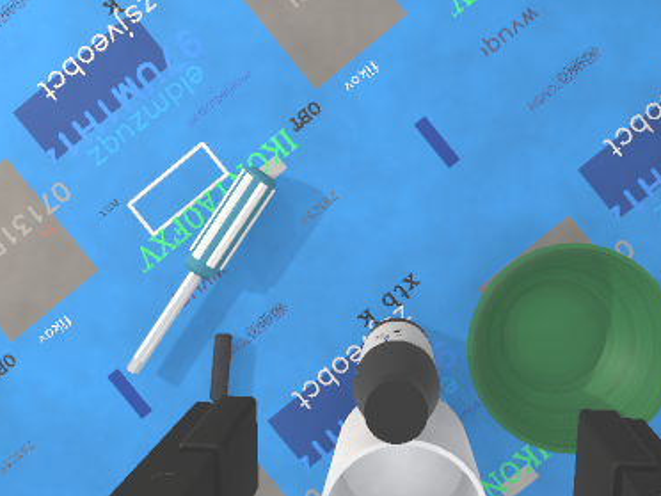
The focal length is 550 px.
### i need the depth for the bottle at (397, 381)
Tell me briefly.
25.4 cm, roughly.

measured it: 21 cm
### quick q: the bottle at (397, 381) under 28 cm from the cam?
yes

